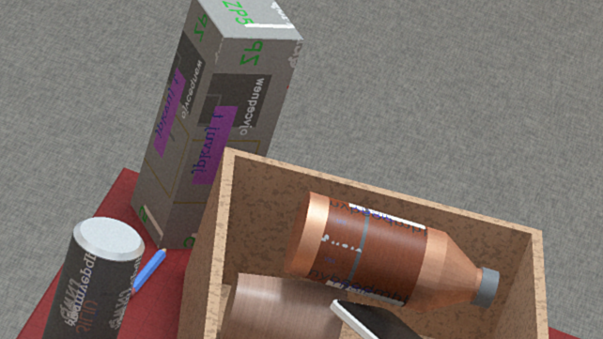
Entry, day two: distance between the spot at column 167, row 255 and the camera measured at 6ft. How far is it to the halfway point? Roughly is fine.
3ft
